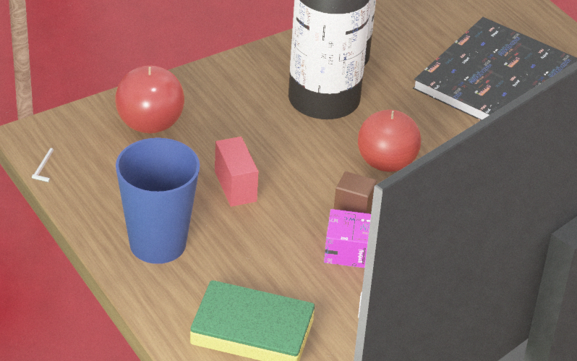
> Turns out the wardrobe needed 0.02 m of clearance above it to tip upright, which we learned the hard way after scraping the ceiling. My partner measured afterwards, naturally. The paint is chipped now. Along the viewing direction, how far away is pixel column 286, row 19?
3.33 m.
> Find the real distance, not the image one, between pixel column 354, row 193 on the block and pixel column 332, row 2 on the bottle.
0.22 m.
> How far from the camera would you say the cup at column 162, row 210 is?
1.64 m.
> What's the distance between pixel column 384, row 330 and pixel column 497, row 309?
0.17 m.
